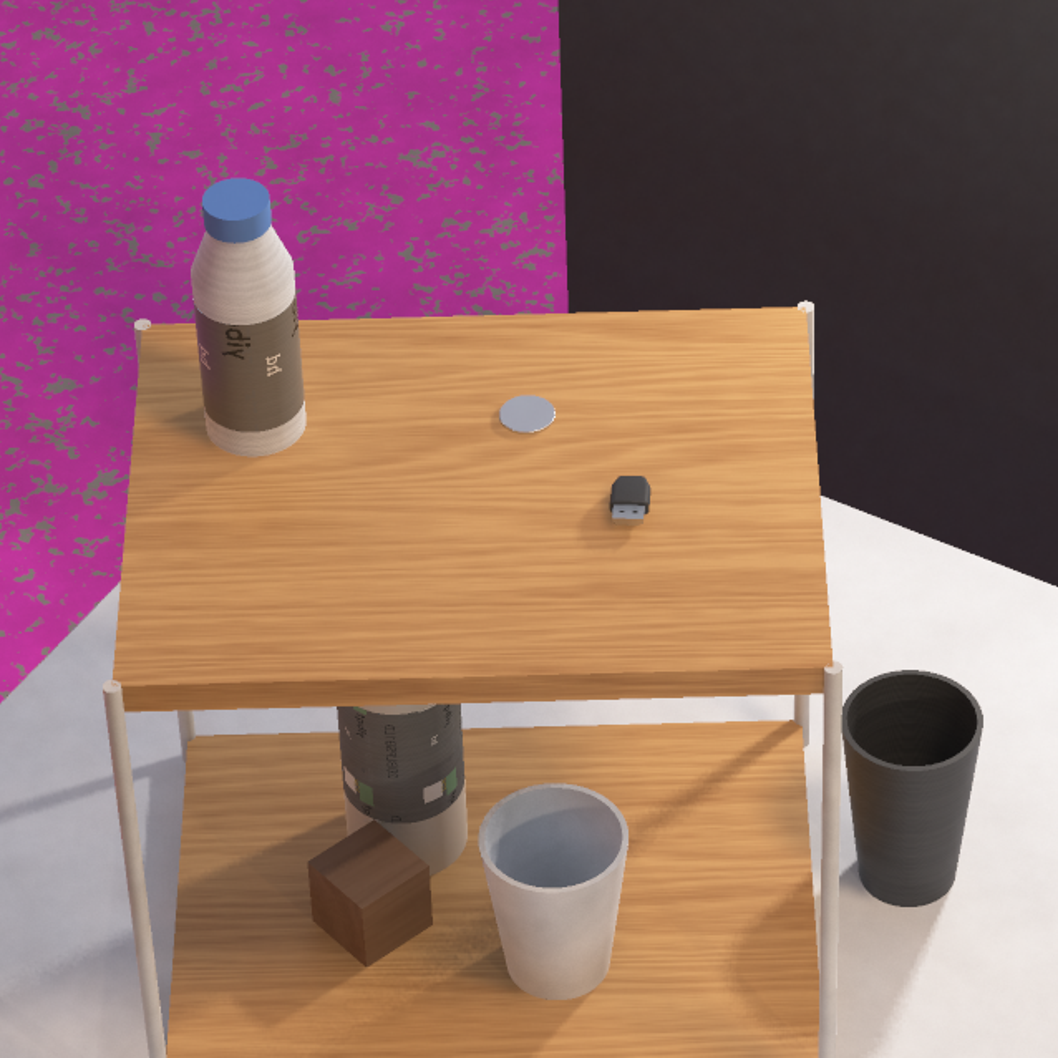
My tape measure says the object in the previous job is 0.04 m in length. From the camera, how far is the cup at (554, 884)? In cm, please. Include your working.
Real size ≈ 10.2 cm
Edge pixels: (541, 785), (589, 990)
Size in the image = √((589 - 541)² + (990 - 785)²) = 211 px
Focal length ≈ 4770 px
Distance = focal length × real size / size in the image = 4770 × 10.2 / 211 = 230.6 cm
